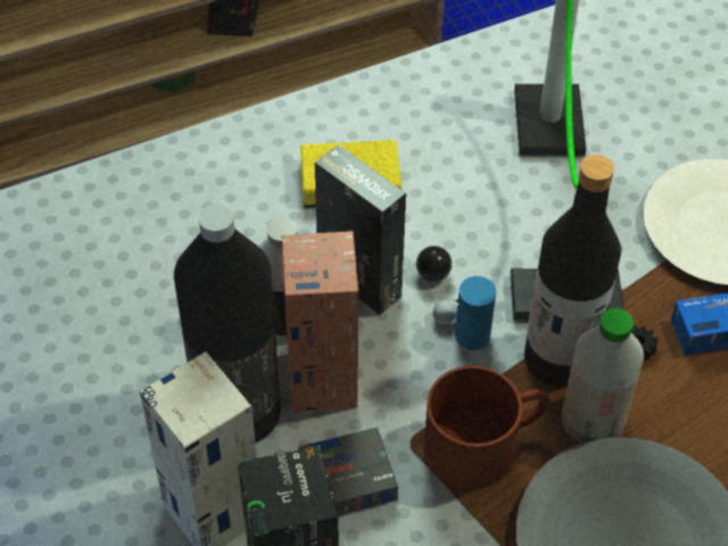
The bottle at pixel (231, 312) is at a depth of 1.31 m.
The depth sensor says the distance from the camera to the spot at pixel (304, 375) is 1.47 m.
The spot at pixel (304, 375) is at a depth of 1.47 m.
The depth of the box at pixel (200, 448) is 1.27 m.
